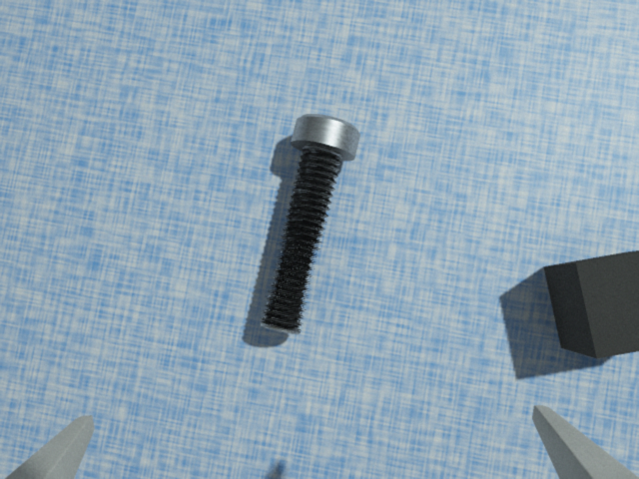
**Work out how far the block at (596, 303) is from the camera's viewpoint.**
9 in.

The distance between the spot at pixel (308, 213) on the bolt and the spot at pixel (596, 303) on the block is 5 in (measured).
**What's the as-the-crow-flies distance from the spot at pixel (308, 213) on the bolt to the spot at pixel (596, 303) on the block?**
5 in.

